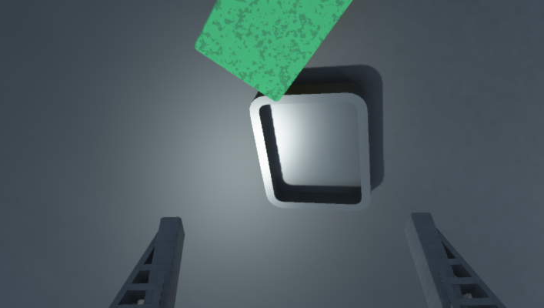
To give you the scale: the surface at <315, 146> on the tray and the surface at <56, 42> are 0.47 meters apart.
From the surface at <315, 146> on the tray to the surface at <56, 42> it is 0.47 meters.
